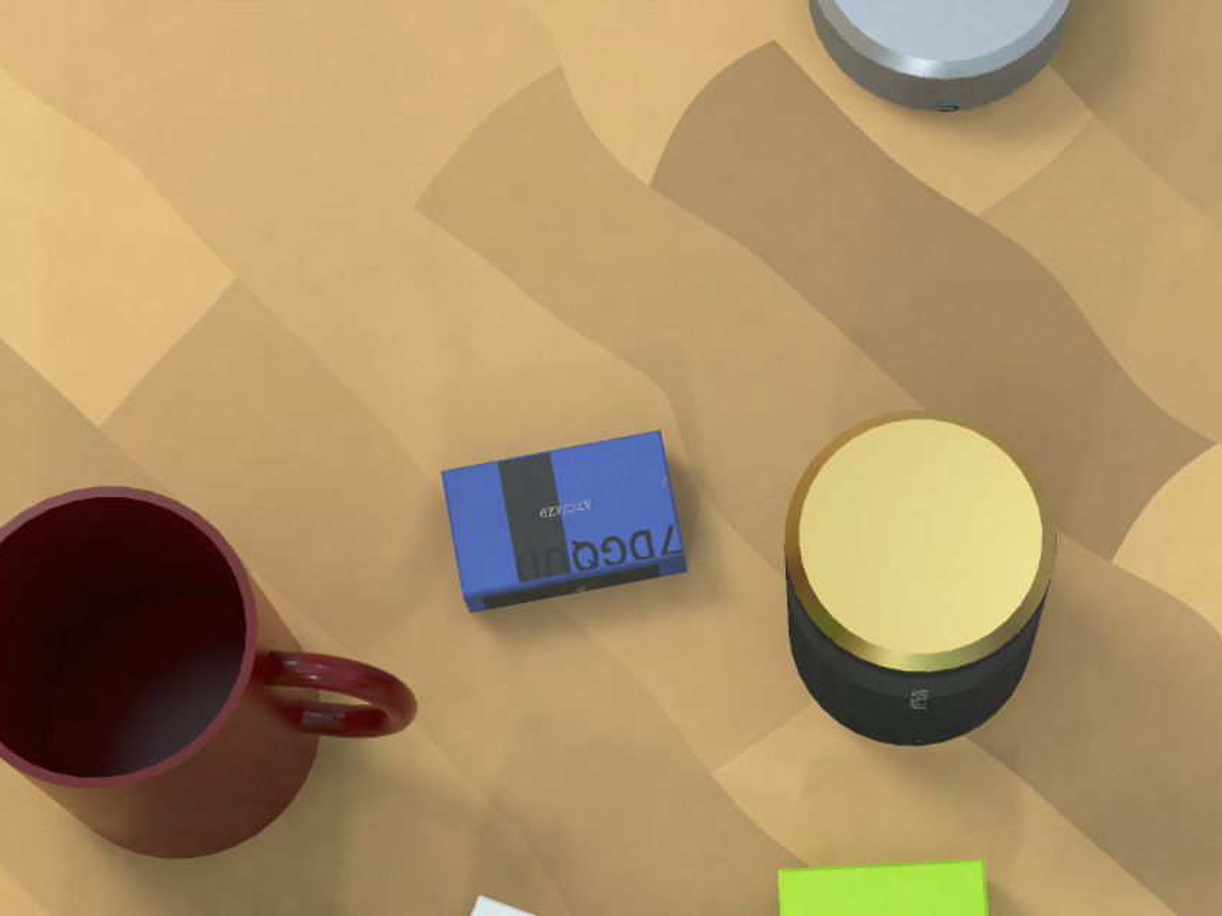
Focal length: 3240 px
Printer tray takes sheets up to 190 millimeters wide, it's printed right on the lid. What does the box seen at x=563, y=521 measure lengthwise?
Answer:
67 millimeters
